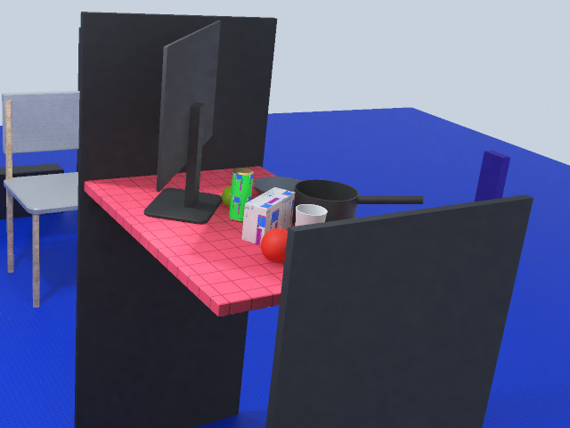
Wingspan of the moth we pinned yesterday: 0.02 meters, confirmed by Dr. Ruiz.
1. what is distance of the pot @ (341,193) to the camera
Approximately 2.17 meters.
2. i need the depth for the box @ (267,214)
Approximately 1.93 meters.
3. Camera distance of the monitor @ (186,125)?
Approximately 2.01 meters.
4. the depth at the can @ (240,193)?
Approximately 2.05 meters.
